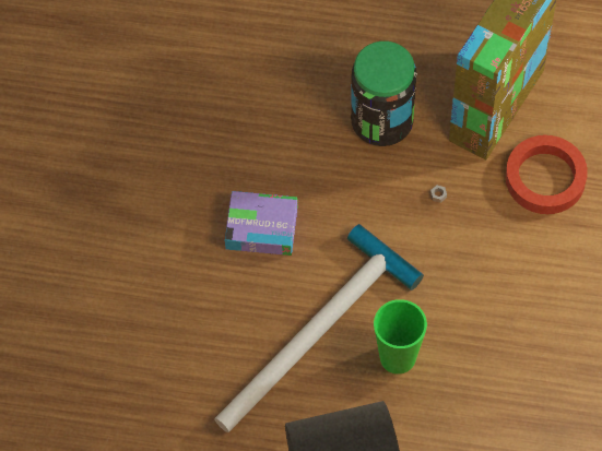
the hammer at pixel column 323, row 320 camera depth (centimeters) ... 263
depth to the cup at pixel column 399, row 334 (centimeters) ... 262
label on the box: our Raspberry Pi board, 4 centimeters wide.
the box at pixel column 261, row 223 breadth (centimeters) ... 9
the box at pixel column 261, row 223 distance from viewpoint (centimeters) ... 269
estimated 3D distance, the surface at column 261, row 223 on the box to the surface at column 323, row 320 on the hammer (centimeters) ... 16
